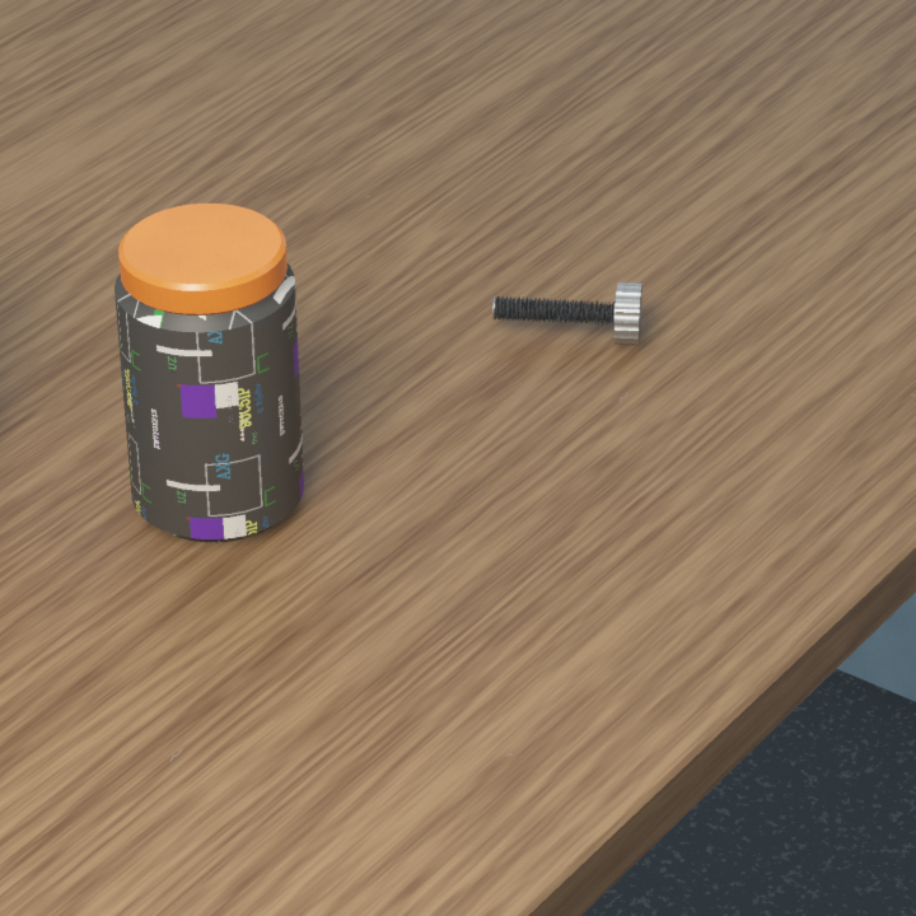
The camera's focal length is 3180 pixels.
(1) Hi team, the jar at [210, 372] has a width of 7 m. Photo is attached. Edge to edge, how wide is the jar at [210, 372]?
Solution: That 7 m doesn't fit this picture. I'd estimate 7 cm.
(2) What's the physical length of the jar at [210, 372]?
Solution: about 14 cm
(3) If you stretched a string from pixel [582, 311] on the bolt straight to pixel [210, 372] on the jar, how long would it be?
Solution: about 24 cm
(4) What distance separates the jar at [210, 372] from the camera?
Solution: about 131 cm
